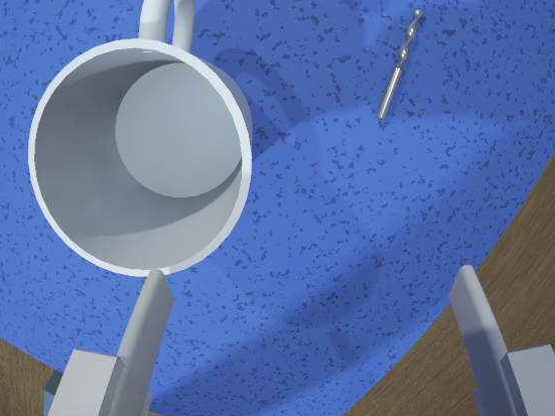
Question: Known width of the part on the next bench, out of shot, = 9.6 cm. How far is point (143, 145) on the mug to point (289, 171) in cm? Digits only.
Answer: 8.7

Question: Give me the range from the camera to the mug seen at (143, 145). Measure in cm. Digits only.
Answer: 18.2

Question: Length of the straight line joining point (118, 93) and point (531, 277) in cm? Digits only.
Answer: 161

